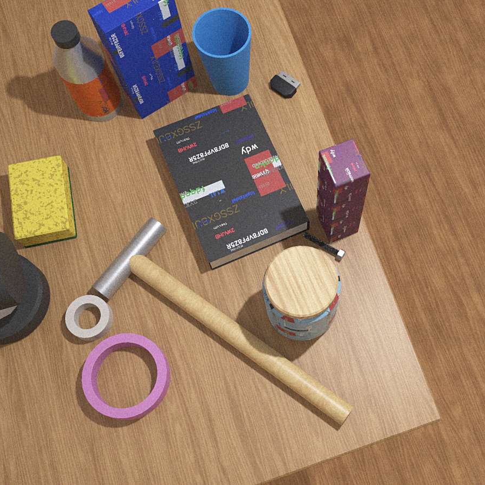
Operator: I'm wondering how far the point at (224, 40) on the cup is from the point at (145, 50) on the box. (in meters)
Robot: 0.131 metres
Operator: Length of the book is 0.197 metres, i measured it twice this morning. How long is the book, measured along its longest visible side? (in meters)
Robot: 0.197 metres
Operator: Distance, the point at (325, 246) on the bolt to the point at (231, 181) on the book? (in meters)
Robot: 0.143 metres
